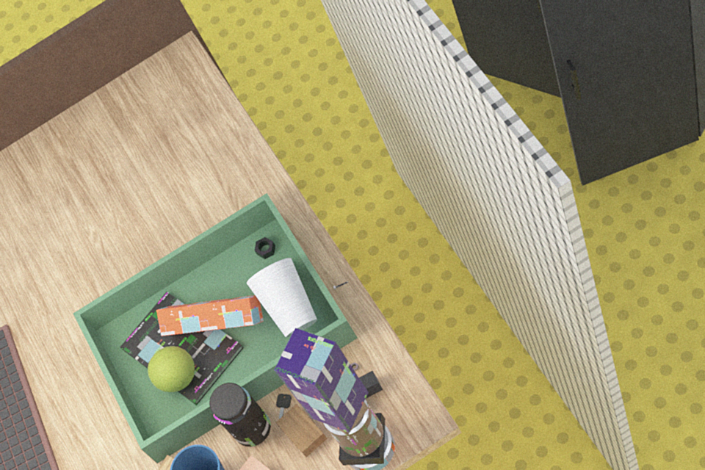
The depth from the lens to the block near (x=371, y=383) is 2.43 metres.
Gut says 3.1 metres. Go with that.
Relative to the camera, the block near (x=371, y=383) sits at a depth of 2.43 metres.
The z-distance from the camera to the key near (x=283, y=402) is 2.48 metres.
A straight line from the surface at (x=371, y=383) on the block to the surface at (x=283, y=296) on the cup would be 0.2 metres long.
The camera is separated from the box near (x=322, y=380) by 2.06 metres.
